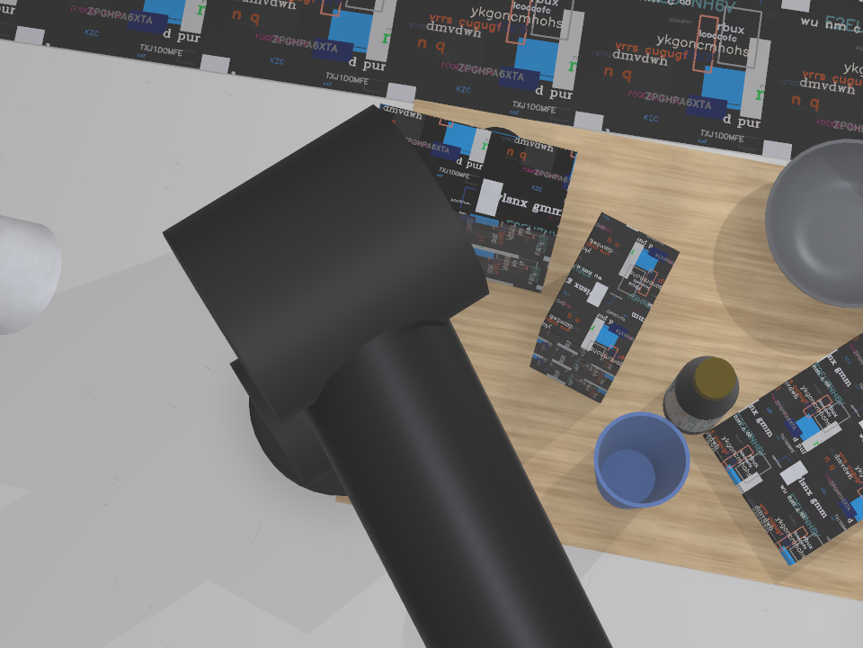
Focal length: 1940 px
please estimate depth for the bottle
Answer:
Depth: 4.6 ft.
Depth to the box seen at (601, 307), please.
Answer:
Estimated at 4.5 ft.
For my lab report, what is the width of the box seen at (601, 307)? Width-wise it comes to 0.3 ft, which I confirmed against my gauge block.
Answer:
0.3 ft wide.
